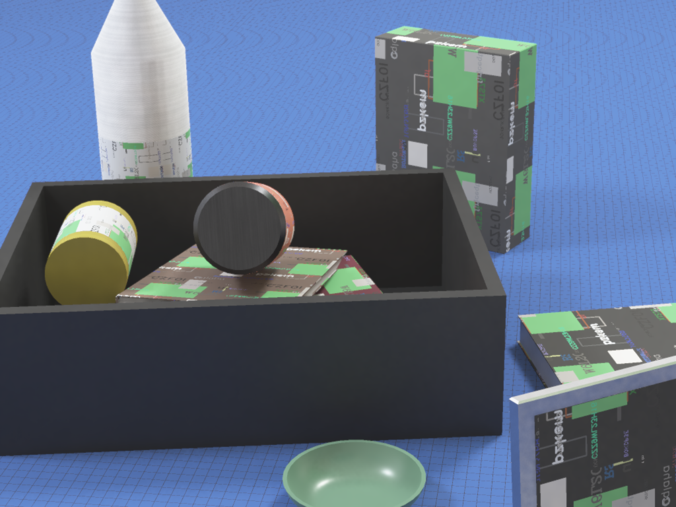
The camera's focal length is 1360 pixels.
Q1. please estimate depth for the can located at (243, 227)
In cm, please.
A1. around 106.9 cm

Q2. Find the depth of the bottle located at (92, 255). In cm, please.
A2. around 108 cm

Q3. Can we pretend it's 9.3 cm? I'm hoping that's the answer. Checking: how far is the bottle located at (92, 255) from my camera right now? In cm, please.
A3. around 108 cm

